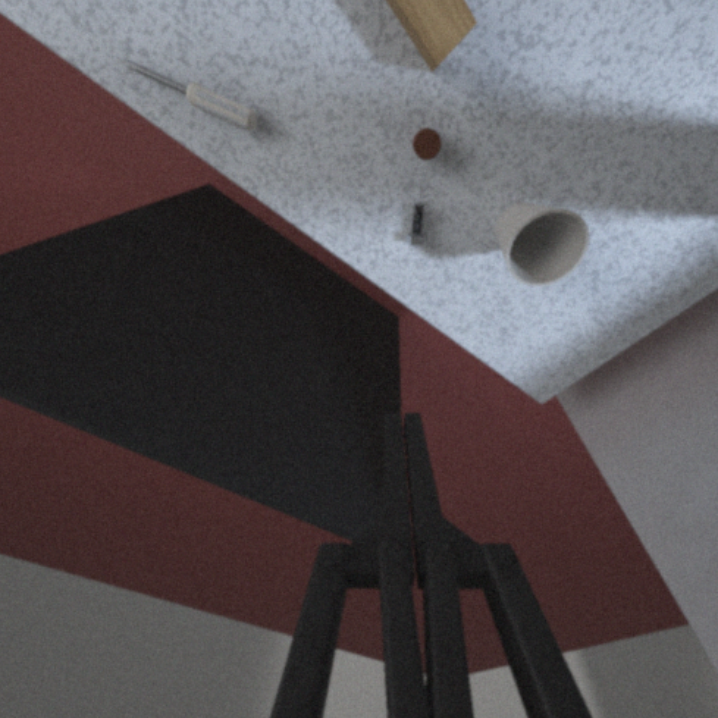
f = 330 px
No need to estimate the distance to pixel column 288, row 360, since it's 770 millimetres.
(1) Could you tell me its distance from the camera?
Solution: 770 millimetres
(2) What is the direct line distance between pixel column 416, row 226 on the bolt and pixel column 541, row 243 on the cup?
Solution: 139 millimetres
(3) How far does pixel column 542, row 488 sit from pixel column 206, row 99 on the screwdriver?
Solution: 2281 millimetres
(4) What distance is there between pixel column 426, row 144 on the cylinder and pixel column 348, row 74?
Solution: 96 millimetres
